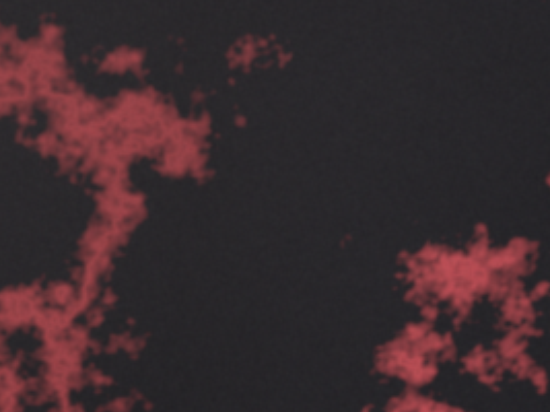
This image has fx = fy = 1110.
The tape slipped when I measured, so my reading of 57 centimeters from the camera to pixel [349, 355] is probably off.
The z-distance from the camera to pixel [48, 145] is 24 centimeters.
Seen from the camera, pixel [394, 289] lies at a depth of 26 centimeters.
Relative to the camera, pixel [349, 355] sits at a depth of 27 centimeters.
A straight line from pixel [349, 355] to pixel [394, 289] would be 2 centimeters long.
